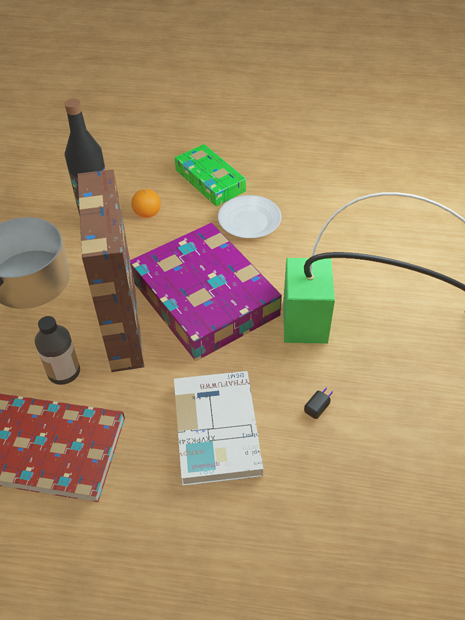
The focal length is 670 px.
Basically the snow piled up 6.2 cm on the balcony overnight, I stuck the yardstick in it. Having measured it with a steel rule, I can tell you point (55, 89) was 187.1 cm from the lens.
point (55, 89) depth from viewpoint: 187.1 cm
